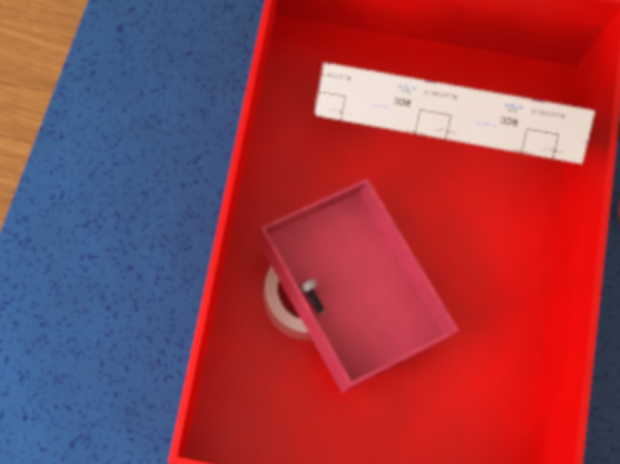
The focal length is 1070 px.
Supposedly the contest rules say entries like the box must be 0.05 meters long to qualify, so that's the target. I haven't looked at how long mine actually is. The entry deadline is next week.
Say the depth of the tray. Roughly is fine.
Around 1.23 meters
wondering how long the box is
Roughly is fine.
Around 0.28 meters
